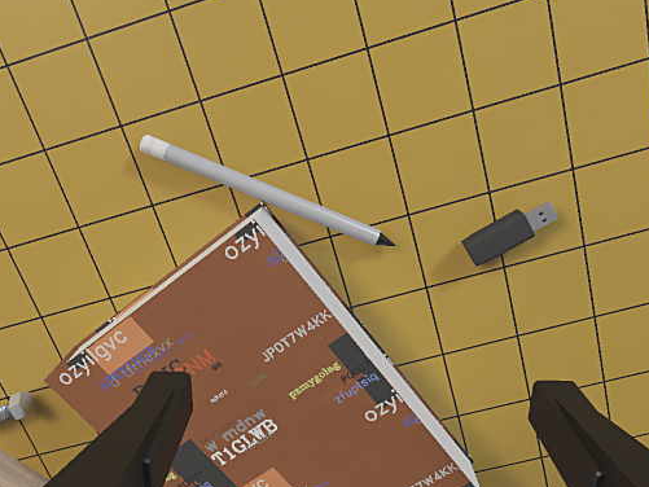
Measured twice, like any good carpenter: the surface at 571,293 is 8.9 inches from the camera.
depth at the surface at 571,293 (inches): 8.9
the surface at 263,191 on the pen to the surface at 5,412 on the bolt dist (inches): 5.8
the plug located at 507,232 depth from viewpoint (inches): 8.2
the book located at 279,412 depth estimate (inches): 8.2
